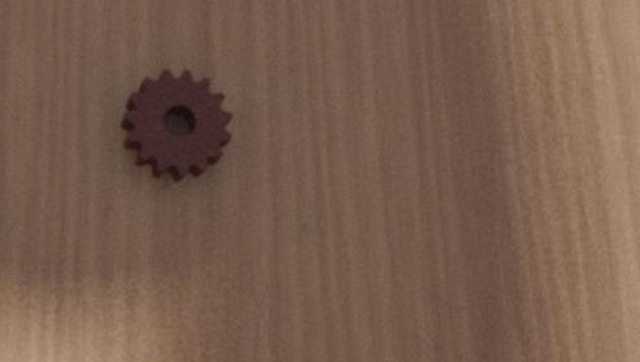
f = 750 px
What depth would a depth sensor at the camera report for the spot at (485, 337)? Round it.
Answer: approximately 21 centimeters
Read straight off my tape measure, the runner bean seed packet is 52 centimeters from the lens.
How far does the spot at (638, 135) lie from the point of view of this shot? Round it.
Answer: approximately 24 centimeters
